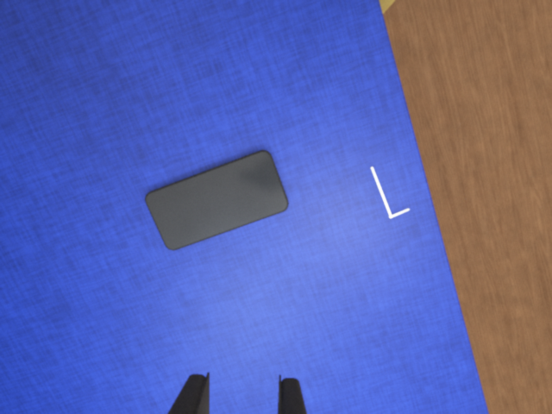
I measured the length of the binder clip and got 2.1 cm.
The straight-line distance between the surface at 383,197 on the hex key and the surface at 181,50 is 25 cm.
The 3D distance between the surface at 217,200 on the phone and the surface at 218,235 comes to 4 cm.
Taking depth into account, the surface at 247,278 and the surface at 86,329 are 20 cm apart.
